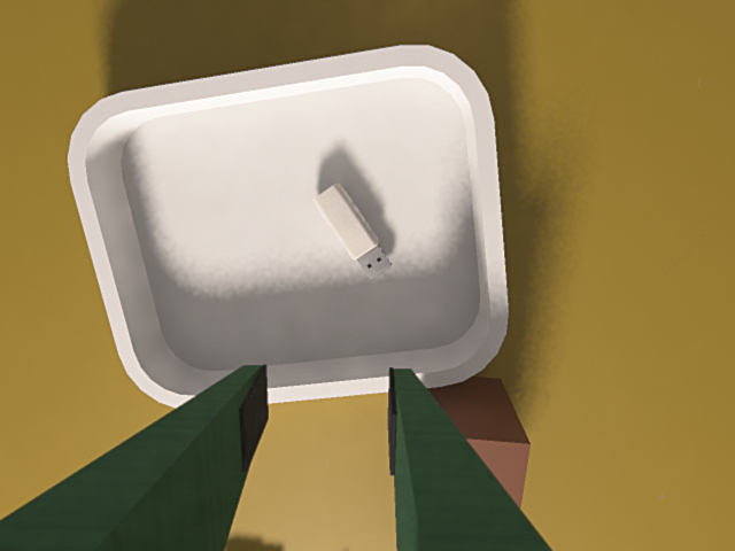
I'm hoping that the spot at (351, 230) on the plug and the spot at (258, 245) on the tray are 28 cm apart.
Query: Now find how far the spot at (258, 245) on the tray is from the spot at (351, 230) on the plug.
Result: 4.7 cm
